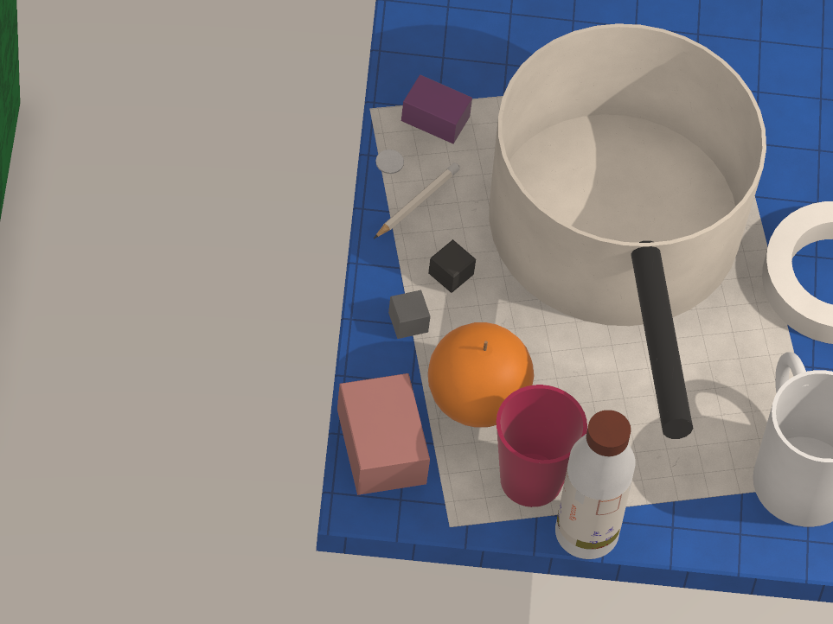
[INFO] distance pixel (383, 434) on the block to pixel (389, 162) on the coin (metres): 0.3
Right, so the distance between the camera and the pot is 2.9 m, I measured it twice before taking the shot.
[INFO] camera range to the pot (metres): 2.9
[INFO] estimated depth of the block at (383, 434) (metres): 2.7
